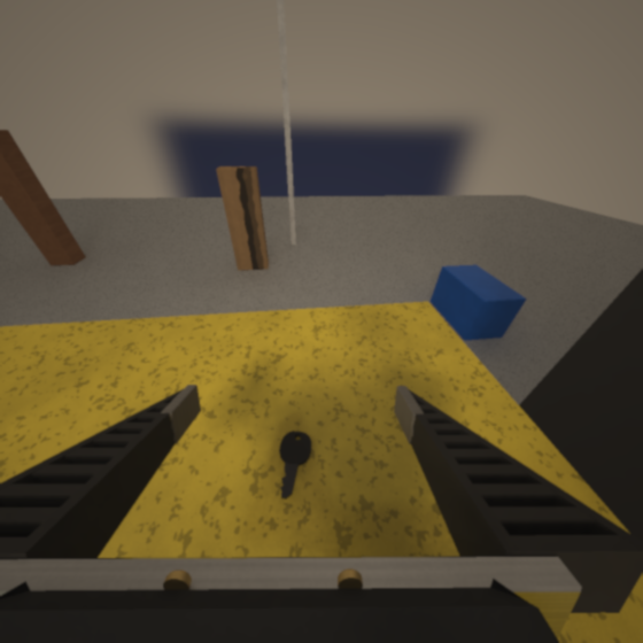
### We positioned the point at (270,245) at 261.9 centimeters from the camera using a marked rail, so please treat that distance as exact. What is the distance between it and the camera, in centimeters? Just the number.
261.9

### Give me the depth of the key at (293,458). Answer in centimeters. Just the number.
17.9

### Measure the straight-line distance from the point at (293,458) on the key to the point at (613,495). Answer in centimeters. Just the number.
66.8

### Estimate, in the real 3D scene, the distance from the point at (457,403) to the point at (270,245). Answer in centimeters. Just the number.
265.2

